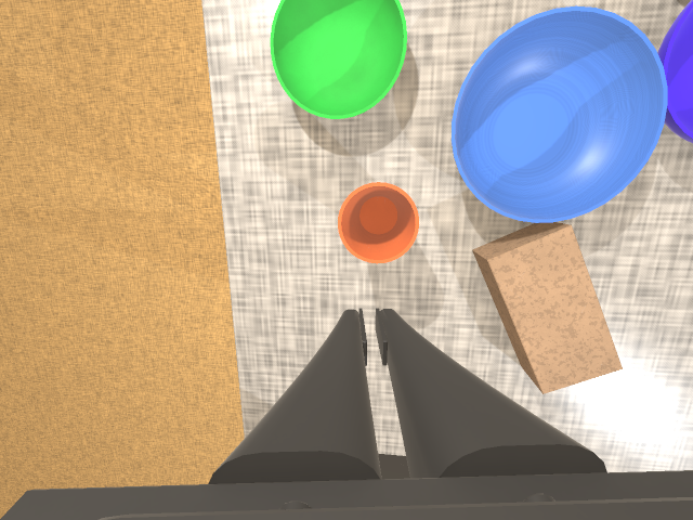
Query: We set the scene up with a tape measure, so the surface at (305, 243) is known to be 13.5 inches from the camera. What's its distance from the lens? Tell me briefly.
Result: The distance from the camera to the surface at (305, 243) is 13.5 inches.
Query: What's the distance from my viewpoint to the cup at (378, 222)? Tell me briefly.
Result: Relative to the camera, the cup at (378, 222) sits at a depth of 12.8 inches.
